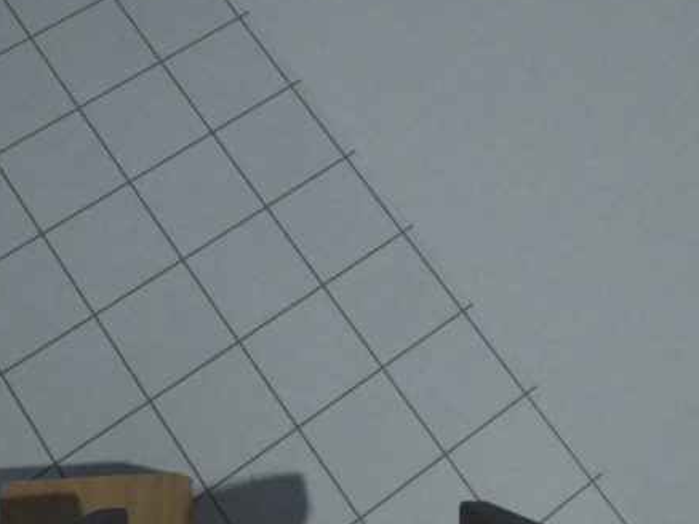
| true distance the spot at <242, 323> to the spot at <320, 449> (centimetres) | 3.8 |
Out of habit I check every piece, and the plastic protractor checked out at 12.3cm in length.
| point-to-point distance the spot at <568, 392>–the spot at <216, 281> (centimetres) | 9.7 |
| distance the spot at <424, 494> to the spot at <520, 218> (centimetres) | 8 |
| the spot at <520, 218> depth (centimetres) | 23 |
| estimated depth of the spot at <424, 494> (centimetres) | 20.5 |
